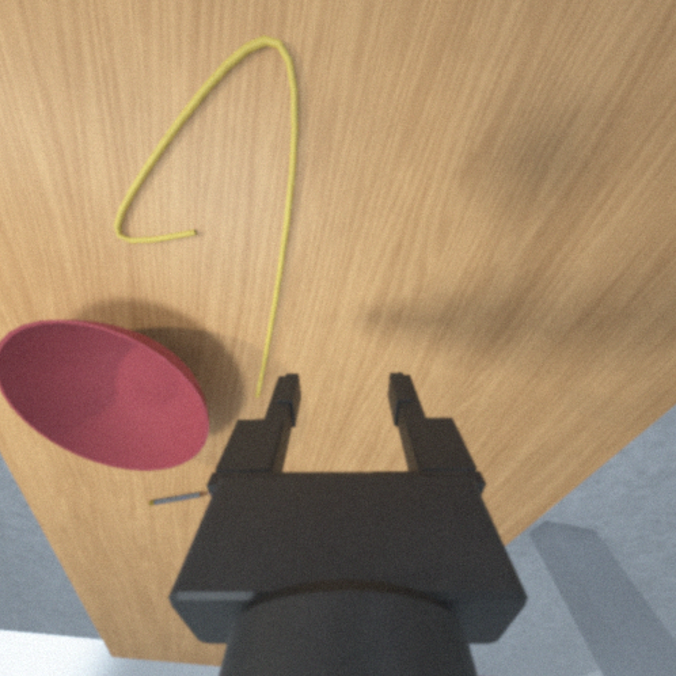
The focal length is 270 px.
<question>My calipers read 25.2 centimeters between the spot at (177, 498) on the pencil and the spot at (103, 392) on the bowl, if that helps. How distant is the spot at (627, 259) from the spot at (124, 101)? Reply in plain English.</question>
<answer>The Euclidean distance from the spot at (124, 101) to the spot at (627, 259) measures 49.5 centimeters.</answer>
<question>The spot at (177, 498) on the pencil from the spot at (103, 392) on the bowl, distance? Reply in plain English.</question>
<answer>The segment joining the spot at (177, 498) on the pencil and the spot at (103, 392) on the bowl has a length of 25.2 centimeters.</answer>
